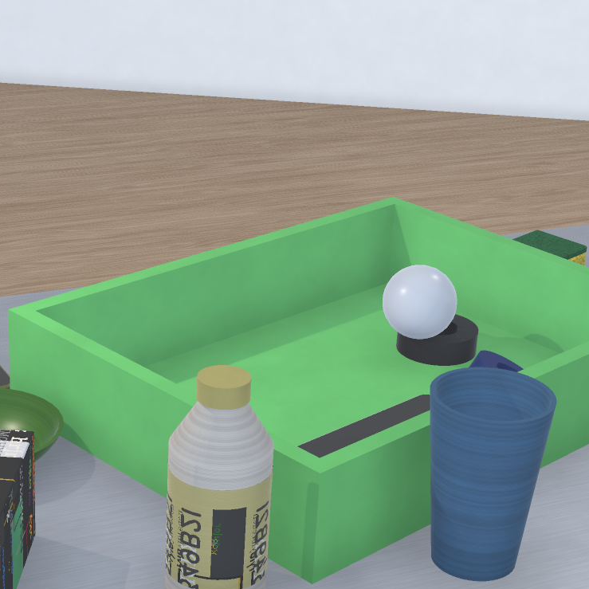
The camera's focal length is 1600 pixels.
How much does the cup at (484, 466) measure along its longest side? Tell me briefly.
Looks like 12.7cm.
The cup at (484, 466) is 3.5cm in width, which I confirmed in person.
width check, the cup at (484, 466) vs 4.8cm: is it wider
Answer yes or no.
no
